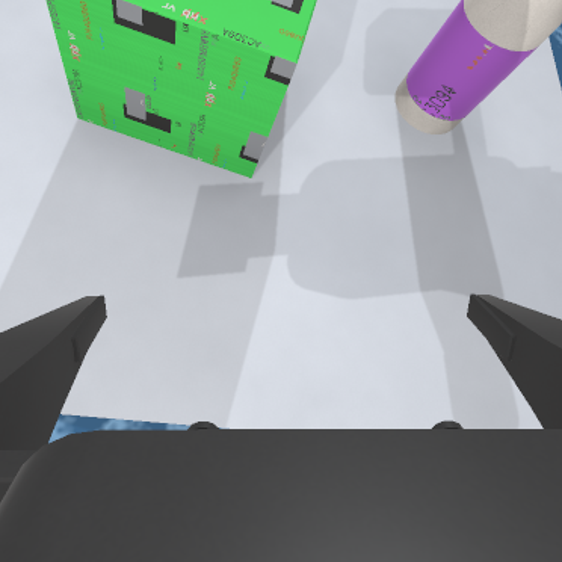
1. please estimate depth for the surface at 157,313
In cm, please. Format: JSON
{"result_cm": 21}
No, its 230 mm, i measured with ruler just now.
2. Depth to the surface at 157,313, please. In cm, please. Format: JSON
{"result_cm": 23}
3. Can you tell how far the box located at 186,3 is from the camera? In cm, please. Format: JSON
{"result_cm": 16.7}
